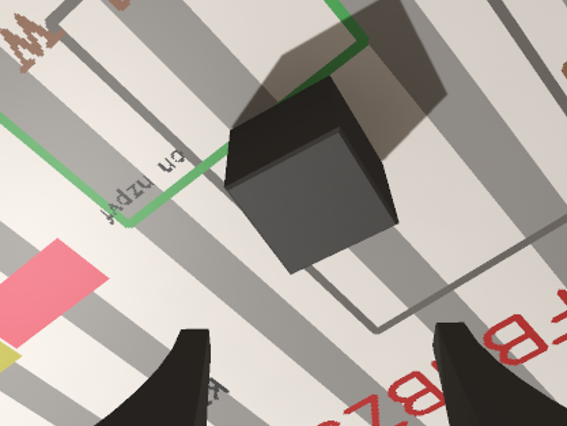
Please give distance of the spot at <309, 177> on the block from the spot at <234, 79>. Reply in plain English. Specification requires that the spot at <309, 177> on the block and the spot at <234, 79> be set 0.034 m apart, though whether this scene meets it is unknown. About 0.045 m.
